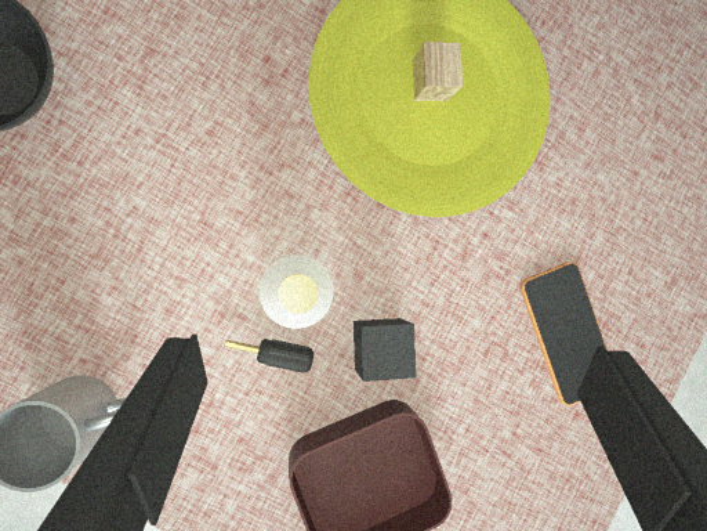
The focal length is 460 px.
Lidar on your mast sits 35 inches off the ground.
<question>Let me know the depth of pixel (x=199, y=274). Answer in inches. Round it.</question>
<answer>18</answer>
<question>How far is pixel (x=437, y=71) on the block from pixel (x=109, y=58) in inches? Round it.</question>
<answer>12</answer>
